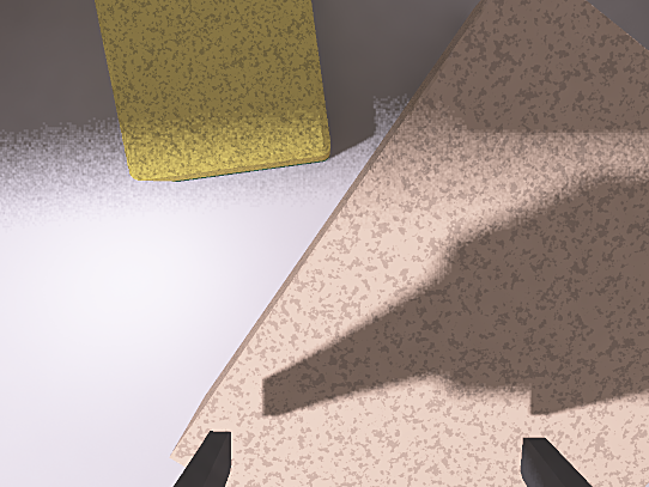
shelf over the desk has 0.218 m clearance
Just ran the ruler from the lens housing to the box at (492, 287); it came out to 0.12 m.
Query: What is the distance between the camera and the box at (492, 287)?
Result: 0.12 m, going by the figure you gave.
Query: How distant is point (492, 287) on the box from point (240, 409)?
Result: 0.086 m
